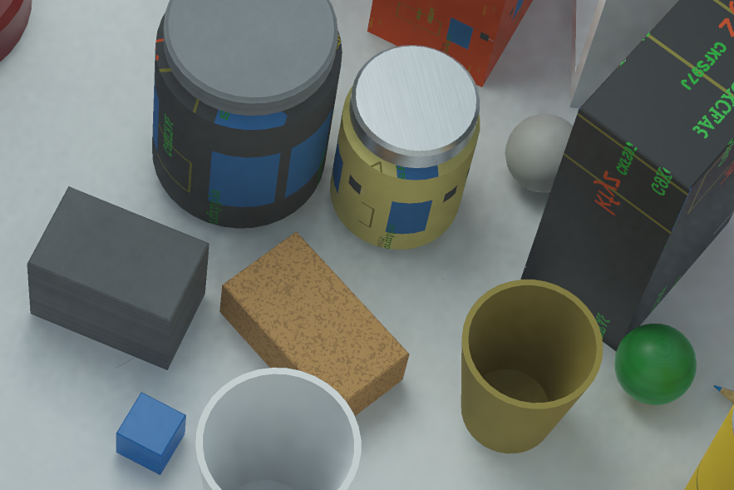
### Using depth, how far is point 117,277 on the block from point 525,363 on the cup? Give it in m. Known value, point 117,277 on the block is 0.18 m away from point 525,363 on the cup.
0.18

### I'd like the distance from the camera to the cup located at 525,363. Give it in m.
1.04

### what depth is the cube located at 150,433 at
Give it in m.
0.99

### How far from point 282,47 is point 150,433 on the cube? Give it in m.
0.17

